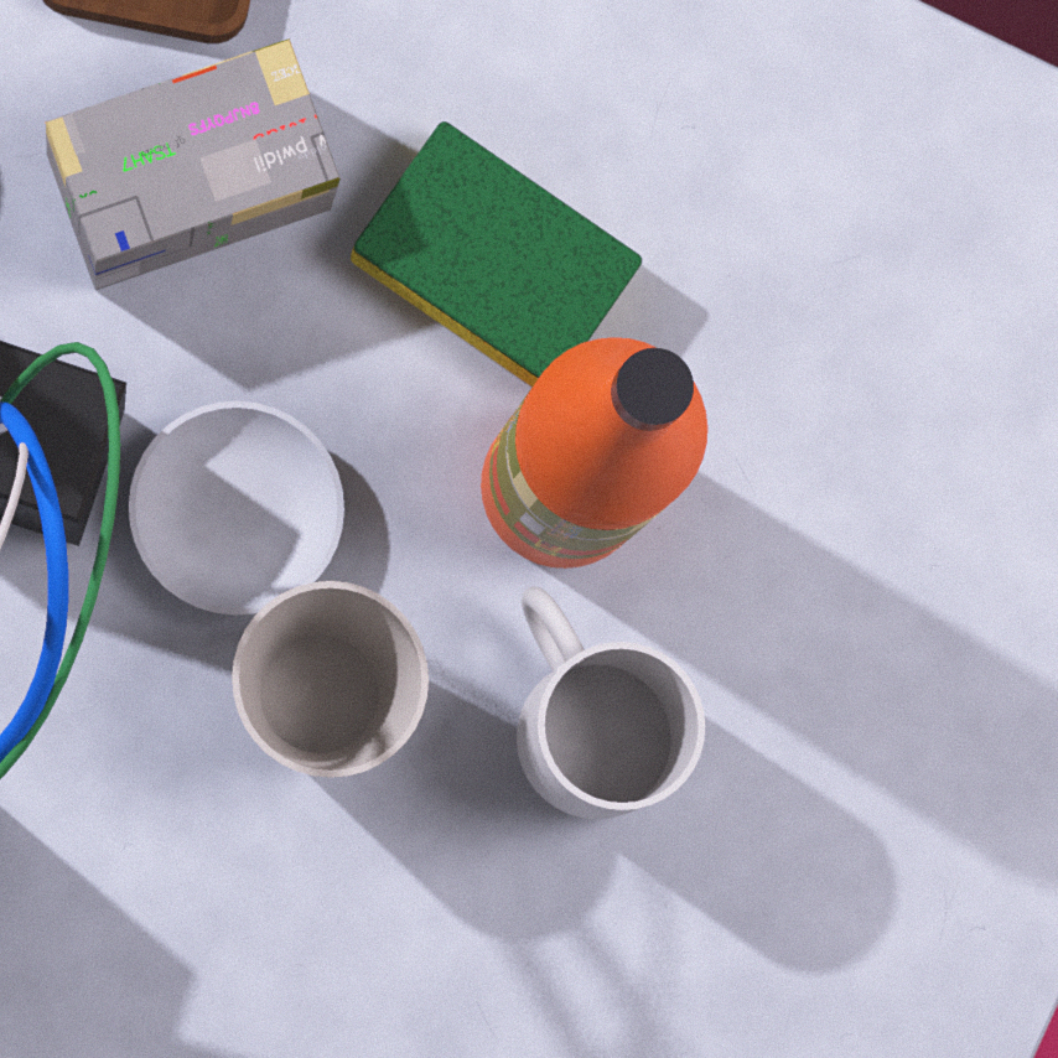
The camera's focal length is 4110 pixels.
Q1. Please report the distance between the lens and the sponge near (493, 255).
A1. approx. 1.86m

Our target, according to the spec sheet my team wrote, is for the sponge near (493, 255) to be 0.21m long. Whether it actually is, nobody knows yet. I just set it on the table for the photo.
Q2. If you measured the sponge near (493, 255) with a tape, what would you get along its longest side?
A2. approx. 0.11m

